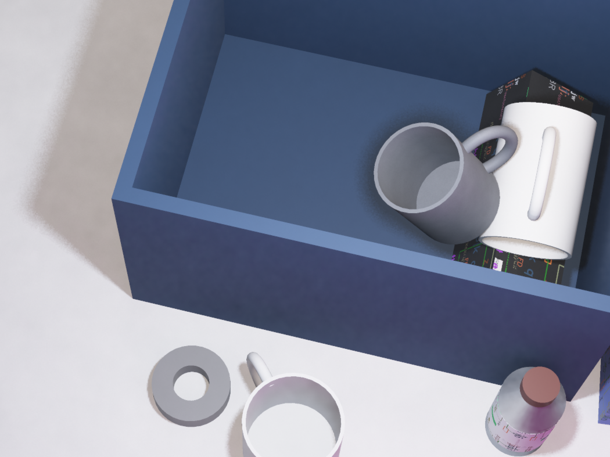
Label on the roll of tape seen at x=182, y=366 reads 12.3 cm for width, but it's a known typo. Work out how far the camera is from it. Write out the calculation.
Physical size ≈ 6.8 cm
Edge pixels: (151, 386), (230, 386)
Size in the image = 230 − 151 = 79 px
Focal length ≈ 1470 px
Depth = focal length × physical size ÷ size in the image = 1470 × 6.8 ÷ 79 = 126.5 cm
